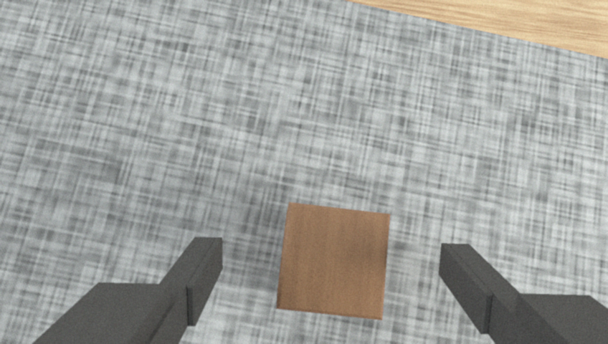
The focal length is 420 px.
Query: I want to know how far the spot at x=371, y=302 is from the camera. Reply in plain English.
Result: The depth is 14.7 cm.
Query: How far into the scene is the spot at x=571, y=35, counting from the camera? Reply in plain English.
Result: That's 23 cm.
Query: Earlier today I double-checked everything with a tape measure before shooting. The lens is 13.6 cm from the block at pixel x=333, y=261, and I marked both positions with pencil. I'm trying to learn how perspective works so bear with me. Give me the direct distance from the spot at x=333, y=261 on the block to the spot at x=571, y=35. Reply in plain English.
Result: Straight line: 17.5 cm.
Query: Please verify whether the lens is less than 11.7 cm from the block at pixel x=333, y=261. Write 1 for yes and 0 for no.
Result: 0
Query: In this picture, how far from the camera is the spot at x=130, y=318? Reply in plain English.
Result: That's 8 cm.
